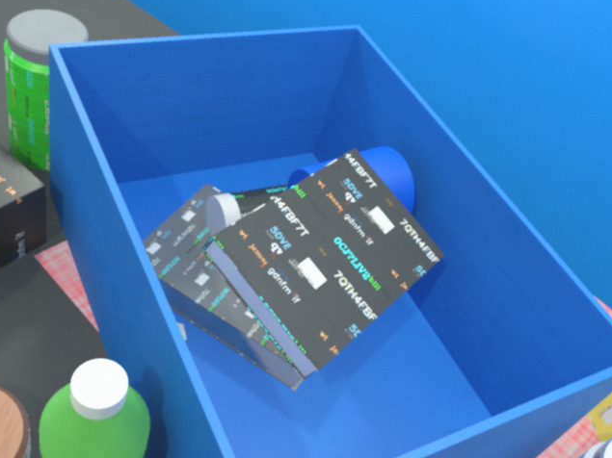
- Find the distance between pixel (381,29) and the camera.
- 109.4 centimetres
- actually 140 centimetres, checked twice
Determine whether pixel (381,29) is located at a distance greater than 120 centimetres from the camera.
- yes
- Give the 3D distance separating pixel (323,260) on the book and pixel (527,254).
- 20.9 centimetres
